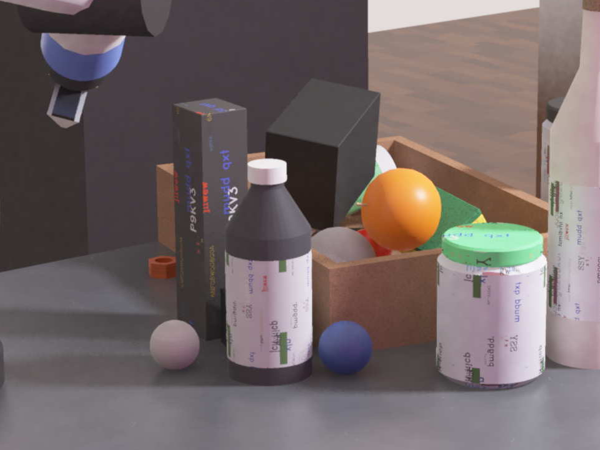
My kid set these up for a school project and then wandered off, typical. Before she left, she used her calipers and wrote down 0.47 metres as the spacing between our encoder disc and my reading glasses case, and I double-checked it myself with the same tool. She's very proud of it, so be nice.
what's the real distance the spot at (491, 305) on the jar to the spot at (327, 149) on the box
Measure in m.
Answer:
around 0.31 metres
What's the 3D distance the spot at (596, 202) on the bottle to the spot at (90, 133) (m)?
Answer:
around 1.39 metres
